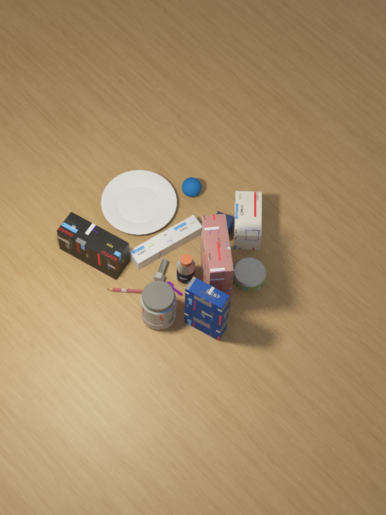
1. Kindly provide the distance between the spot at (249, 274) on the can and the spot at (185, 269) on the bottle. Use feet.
0.5 ft
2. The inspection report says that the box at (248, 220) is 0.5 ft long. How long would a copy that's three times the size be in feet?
1.5 ft
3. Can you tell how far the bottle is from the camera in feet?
9.2 ft
